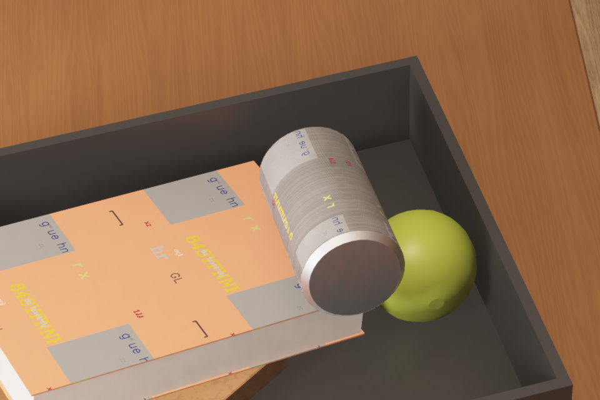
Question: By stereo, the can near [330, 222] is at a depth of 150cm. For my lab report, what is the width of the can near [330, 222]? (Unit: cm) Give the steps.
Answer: Depth: about 150.0 cm (given)
Endpoints: (282, 241), (378, 200)
Size in pixels = sqrt((378 - 282)^2 + (241 - 200)^2) = 104 px
Focal length: about 2230 px
Real size = depth * size in pixels / focal length = 150.0 * 104 / 2230 = 7.0 cm
